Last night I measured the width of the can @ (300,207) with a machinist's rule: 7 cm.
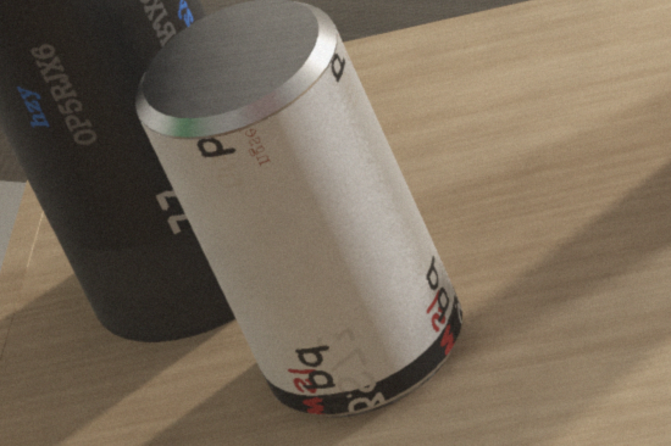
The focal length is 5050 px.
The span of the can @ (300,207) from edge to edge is 7 cm.
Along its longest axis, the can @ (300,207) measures 14 cm.
